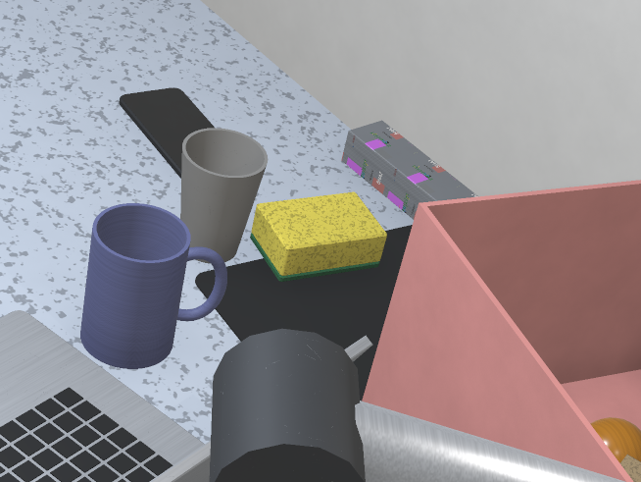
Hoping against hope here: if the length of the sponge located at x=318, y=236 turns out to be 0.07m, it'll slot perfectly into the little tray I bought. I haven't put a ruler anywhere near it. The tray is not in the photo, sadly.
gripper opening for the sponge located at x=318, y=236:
0.08m
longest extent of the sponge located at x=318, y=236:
0.12m
